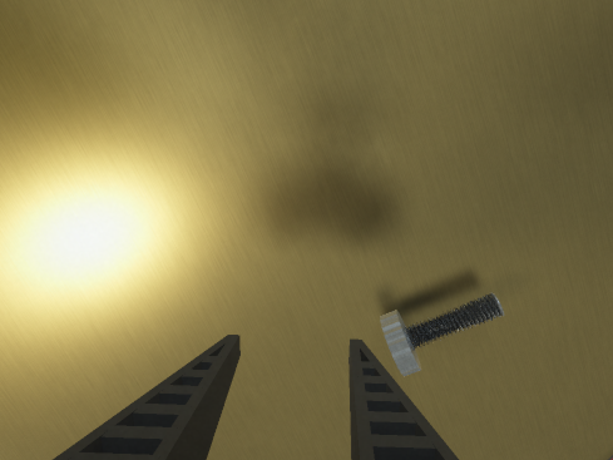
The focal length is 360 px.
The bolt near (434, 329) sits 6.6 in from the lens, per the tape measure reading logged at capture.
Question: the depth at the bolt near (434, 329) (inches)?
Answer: 6.6 in

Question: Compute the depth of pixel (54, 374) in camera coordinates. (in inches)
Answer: 8.6 in

